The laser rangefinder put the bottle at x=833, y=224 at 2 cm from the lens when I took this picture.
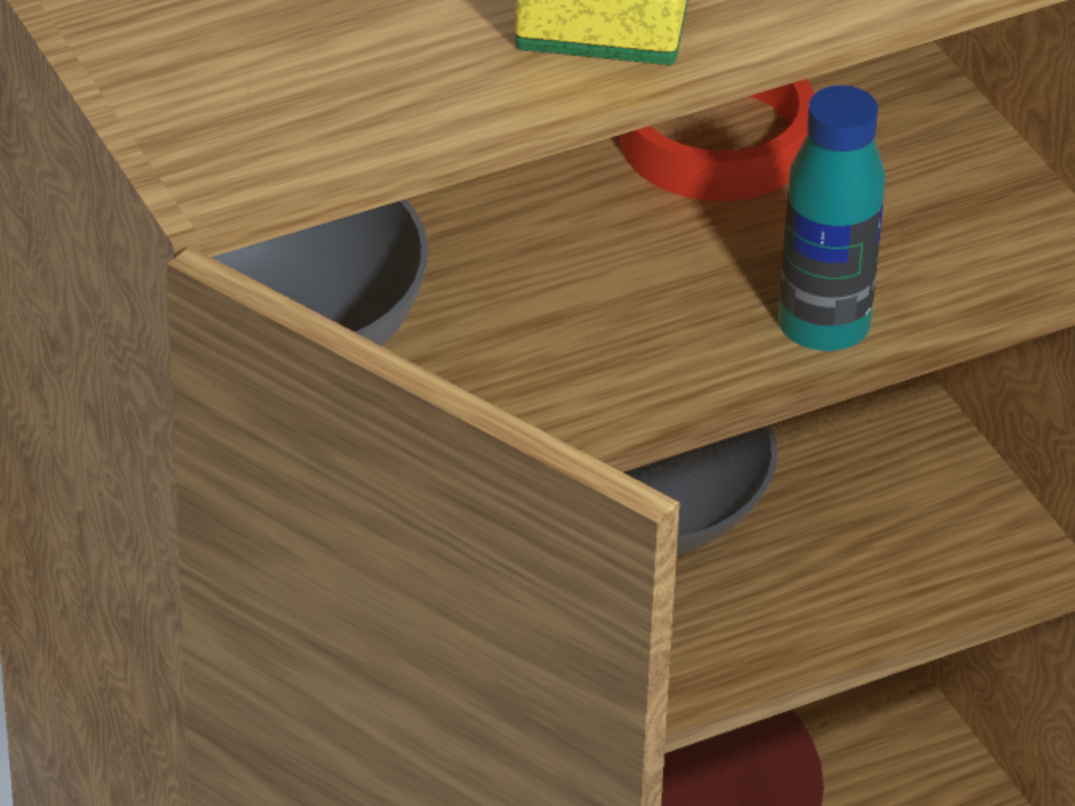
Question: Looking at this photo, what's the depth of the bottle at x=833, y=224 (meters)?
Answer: 2 cm can't be right. It looks like about 1.97 m.

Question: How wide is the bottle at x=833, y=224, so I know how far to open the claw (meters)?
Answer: 0.04 m

